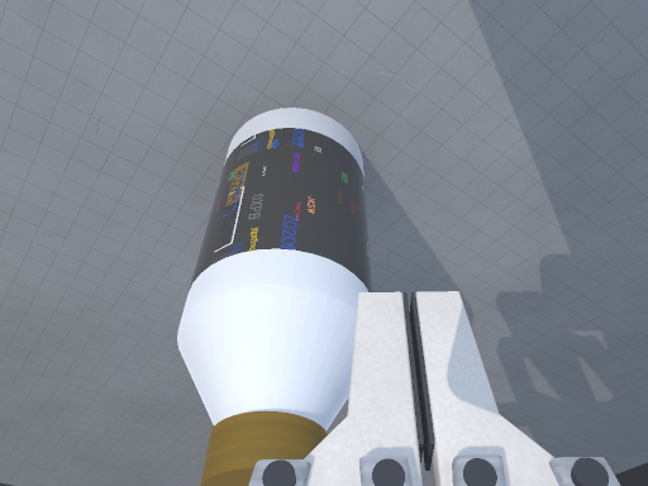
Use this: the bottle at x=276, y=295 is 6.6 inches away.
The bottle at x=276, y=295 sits 6.6 inches from the camera.
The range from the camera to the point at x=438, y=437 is 3.9 inches.
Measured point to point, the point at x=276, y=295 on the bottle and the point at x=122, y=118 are 6 inches apart.
